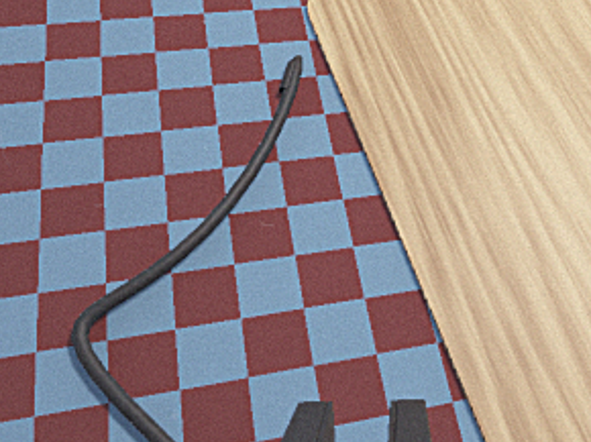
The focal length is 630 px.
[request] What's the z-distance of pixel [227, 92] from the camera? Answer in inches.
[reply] 10.8 in
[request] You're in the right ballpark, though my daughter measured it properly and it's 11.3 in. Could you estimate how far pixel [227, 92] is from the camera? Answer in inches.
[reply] 11.3 in
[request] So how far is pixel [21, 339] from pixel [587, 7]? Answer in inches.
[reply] 11.4 in
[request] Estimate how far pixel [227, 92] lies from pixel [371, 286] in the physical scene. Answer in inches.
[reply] 4.4 in
